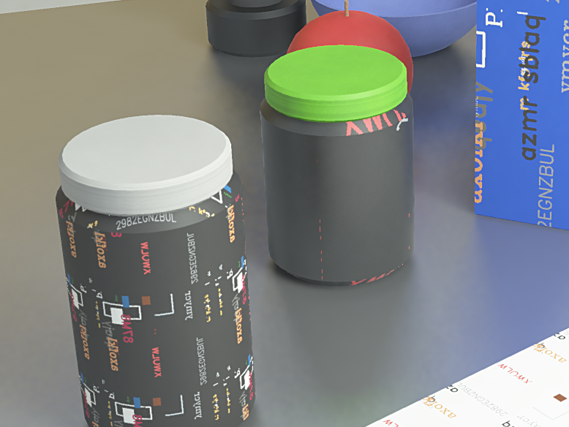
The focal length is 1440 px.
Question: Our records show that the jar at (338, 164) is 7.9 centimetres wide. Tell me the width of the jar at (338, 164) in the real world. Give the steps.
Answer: Physical size ≈ 7.9 cm (from the question)
No estimate is needed, so the answer is 7.9 cm.
